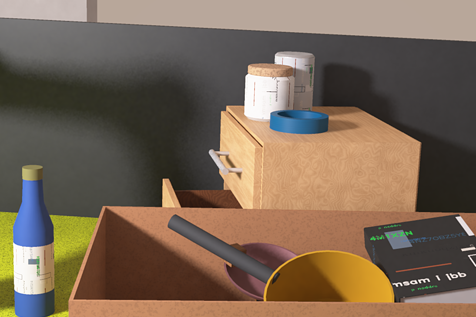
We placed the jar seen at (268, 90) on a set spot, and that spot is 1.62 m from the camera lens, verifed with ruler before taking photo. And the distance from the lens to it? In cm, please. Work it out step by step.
Depth ≈ 162.0 cm (from the question)
So the depth is 162.0 cm.
